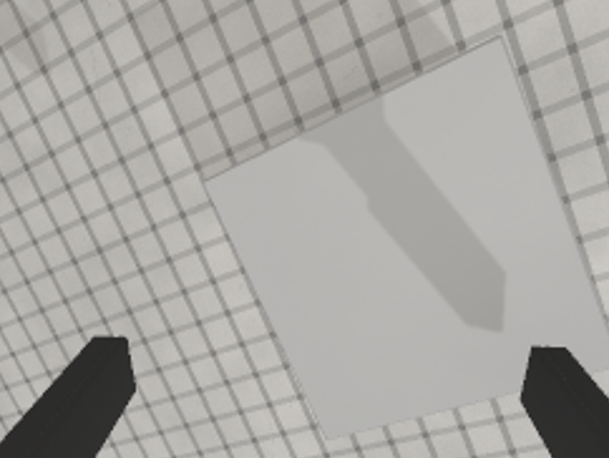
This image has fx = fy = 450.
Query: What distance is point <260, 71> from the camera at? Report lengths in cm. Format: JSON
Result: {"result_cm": 16.9}
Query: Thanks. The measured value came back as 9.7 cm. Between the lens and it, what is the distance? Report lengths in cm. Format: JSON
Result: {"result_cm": 9.7}
